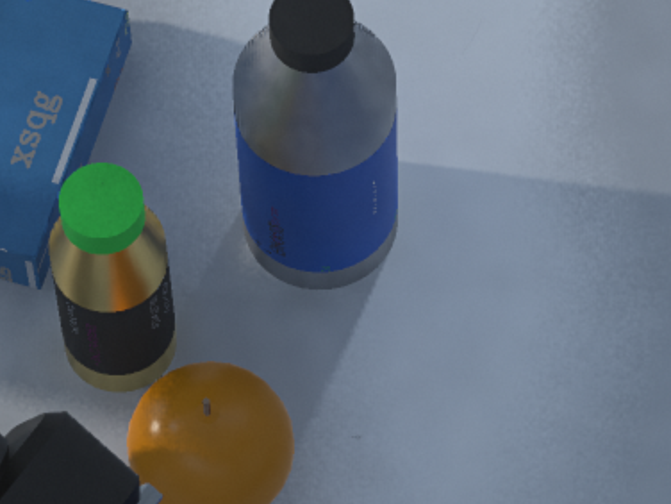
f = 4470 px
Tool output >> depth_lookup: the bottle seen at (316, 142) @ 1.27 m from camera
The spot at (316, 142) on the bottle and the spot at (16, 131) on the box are 0.12 m apart.
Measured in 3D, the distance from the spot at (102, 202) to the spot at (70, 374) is 0.09 m.
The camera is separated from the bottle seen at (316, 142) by 1.27 m.
